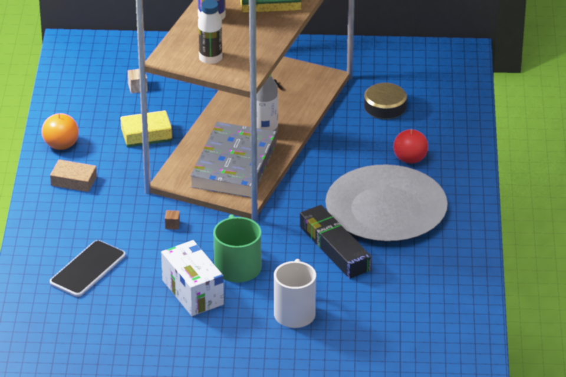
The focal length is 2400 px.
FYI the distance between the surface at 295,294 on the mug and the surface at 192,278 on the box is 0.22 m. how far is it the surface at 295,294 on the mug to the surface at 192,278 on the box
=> 0.22 m
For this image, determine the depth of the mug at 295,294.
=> 4.87 m
